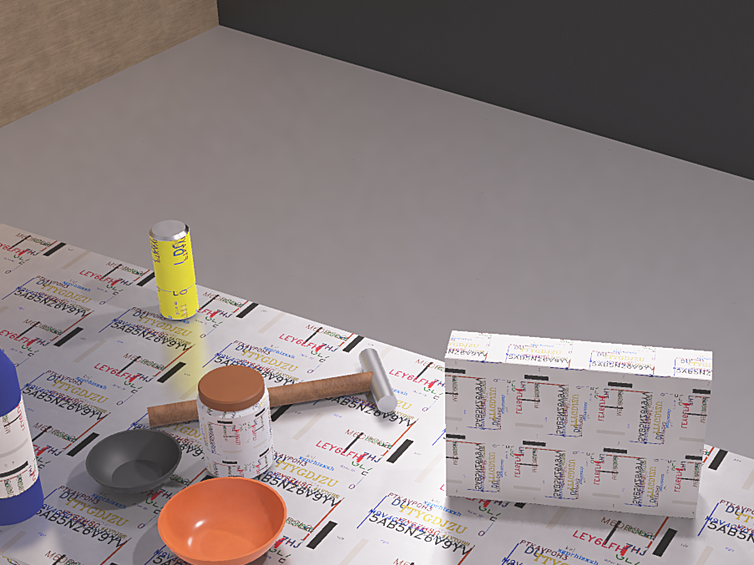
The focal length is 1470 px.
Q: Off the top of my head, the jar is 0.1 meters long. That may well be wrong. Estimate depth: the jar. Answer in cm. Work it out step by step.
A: Real span ≈ 13.1 cm
Endpoints: (229, 366), (240, 476)
Apparent span = √((240 - 229)² + (476 - 366)²) = 111 px
Distance from the camera = focal length · real span / apparent span = 1470 · 13.1 / 111 = 173.5 cm
